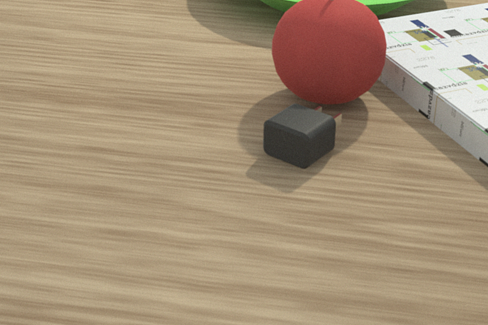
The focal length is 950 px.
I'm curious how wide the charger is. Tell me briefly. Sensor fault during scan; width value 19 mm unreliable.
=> The width of the charger is 38 mm.
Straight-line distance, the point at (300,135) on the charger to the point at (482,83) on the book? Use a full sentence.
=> Measured point to point, the point at (300,135) on the charger and the point at (482,83) on the book are 123 mm apart.
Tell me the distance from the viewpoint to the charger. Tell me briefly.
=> The charger sits 468 mm from the camera.
